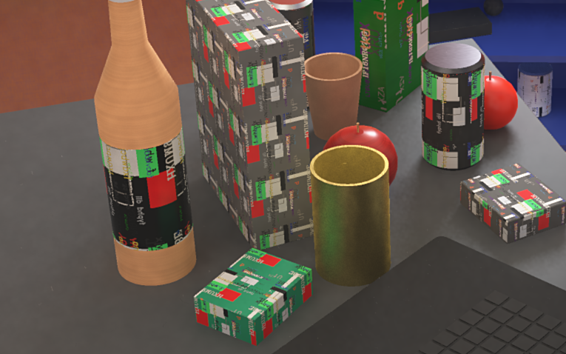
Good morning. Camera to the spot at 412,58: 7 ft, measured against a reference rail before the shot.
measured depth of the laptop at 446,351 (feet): 5.3
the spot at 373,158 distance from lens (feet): 5.7
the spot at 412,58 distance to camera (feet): 7
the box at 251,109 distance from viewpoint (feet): 5.6
